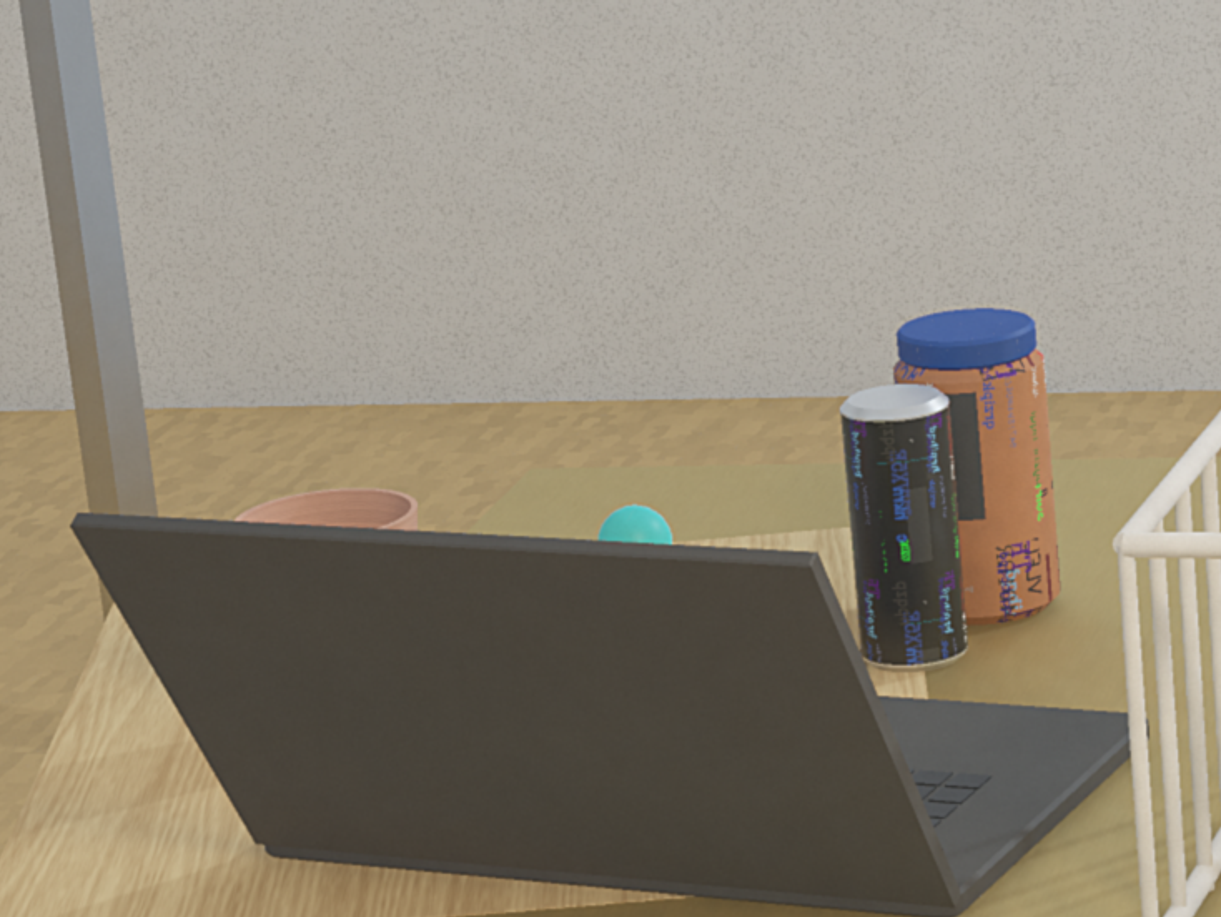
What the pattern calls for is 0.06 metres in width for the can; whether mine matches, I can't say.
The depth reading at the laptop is 1.87 metres.
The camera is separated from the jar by 2.24 metres.
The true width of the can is 0.05 metres.
